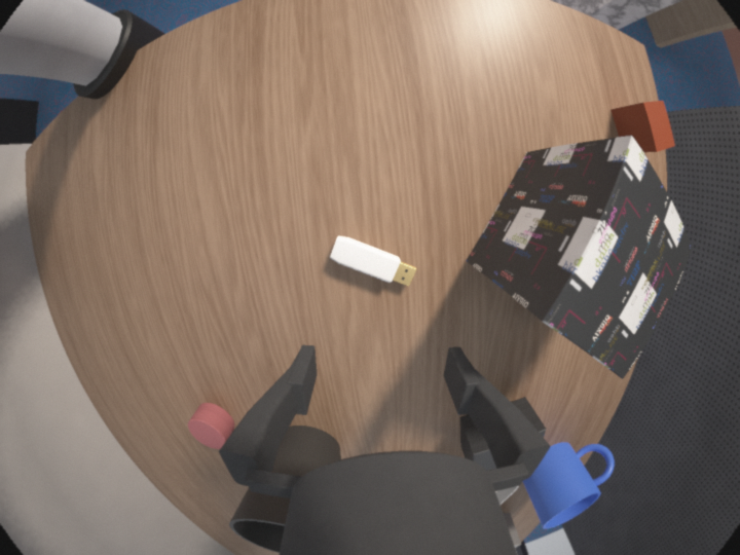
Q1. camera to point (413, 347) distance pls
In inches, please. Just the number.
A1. 7.6

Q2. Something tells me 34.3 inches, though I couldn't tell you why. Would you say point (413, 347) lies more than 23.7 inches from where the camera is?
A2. no

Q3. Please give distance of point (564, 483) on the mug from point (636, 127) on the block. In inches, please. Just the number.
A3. 13.7

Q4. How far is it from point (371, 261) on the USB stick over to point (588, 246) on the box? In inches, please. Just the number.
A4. 4.6

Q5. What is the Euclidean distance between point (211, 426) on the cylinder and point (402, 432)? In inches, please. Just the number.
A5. 6.8

